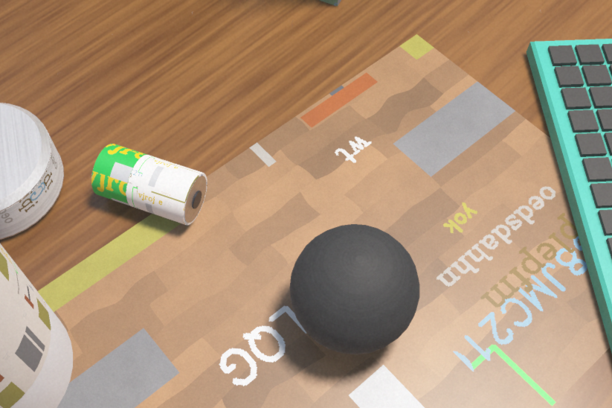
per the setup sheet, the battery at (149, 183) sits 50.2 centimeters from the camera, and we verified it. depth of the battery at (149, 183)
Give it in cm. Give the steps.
Distance = 50.2 cm (from the question)
There's nothing to calculate: the depth is 50.2 cm.
